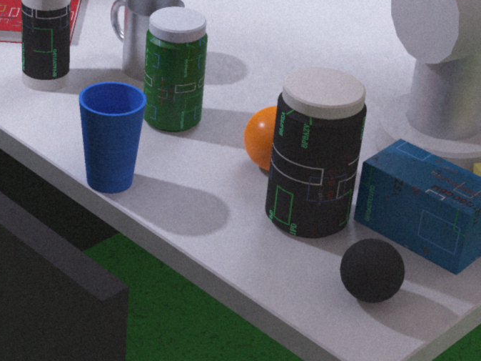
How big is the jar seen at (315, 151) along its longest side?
Approx. 163 mm

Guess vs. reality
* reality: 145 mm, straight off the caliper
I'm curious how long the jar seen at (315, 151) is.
145 mm

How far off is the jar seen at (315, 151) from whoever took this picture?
Approx. 956 mm

